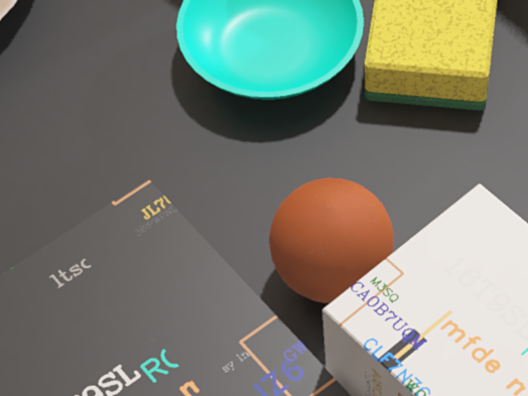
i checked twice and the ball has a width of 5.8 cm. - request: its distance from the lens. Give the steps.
Physical size = 5.8 cm (your figure)
Endpoints: (279, 273), (375, 196)
Size in pixels = √((375 - 279)² + (273 - 196)²) = 123 px
Focal length ≈ 1510 px
Distance from the camera = focal length · physical size / size in pixels = 1510 · 5.8 / 123 = 71.2 cm
